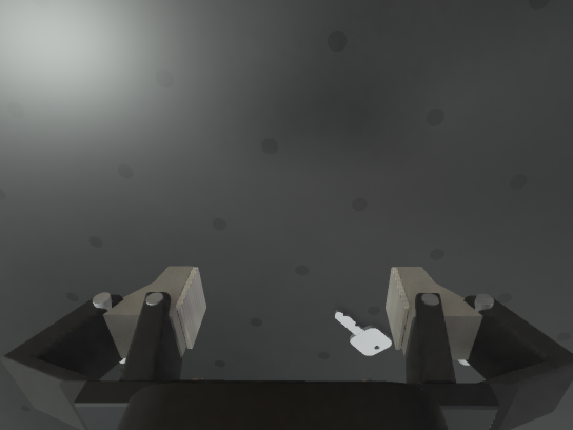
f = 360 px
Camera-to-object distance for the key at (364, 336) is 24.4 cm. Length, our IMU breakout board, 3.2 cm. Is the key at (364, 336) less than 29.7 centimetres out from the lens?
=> yes
